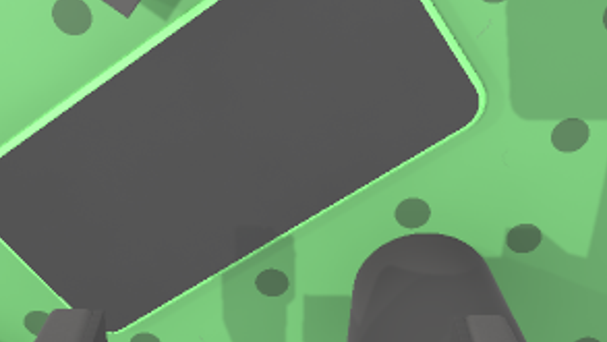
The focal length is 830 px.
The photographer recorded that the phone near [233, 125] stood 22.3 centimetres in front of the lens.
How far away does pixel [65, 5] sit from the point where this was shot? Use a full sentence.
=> Seen from the camera, pixel [65, 5] lies at a depth of 21.7 centimetres.
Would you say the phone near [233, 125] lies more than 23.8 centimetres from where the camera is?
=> no
